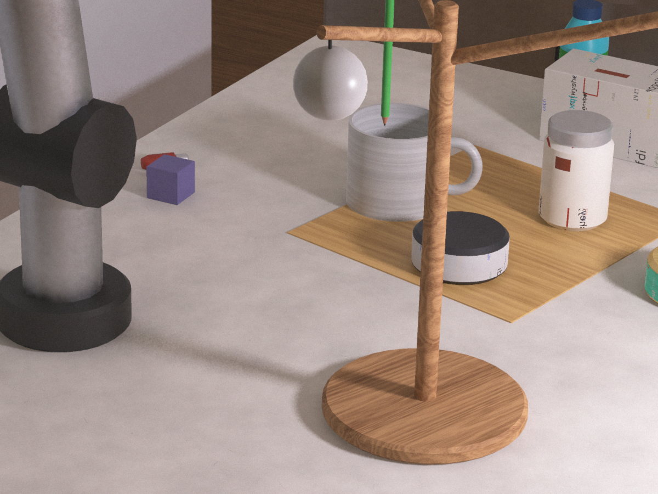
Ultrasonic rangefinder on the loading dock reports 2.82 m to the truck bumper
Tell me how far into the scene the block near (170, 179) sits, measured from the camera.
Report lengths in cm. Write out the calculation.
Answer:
Real size ≈ 4.5 cm
Opposite edges: (146, 179), (194, 179)
Apparent size = 194 - 146 = 48 px
Focal length ≈ 2030 px
Depth = focal length · real size / apparent size = 2030 · 4.5 / 48 = 190.3 cm
